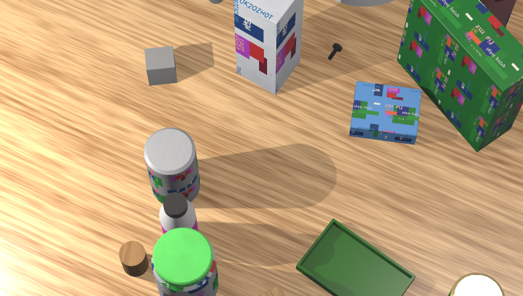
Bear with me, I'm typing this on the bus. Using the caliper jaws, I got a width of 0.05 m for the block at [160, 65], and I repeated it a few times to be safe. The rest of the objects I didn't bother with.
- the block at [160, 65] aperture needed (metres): 0.05
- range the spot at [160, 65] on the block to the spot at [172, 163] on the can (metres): 0.25
